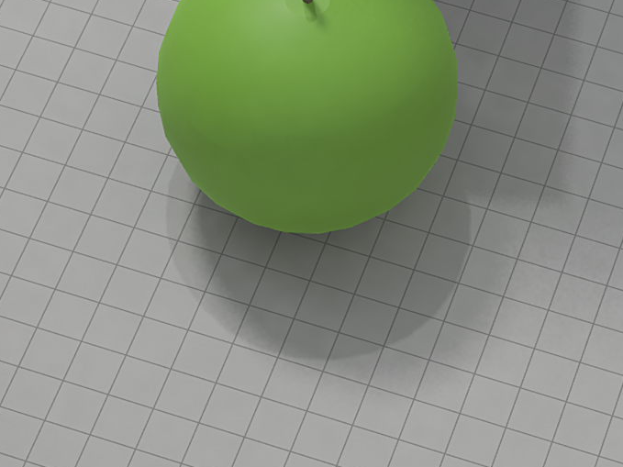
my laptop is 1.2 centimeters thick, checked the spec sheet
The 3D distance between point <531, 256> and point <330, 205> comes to 6 centimeters.
